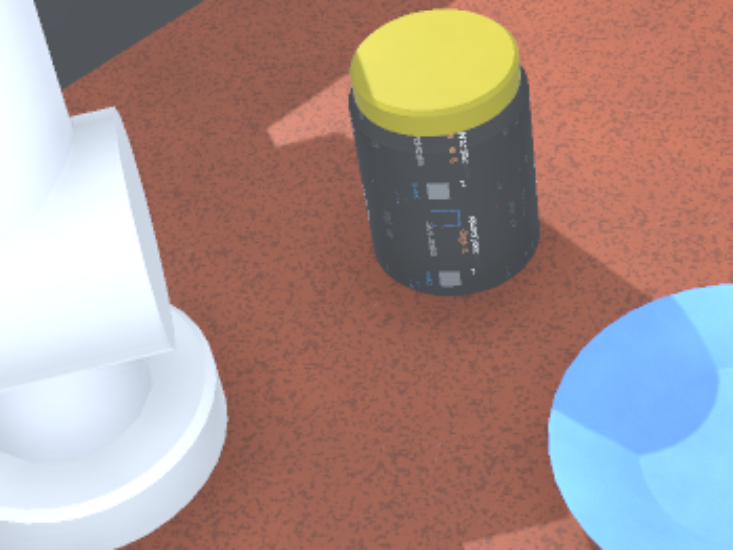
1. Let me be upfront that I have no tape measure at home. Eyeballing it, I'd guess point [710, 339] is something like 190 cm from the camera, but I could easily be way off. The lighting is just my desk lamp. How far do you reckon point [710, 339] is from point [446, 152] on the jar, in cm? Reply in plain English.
approx 14.3 cm
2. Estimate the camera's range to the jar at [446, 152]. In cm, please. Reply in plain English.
Around 68.6 cm.
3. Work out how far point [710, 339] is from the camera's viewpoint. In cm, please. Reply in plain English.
Somewhere near 70.9 cm.
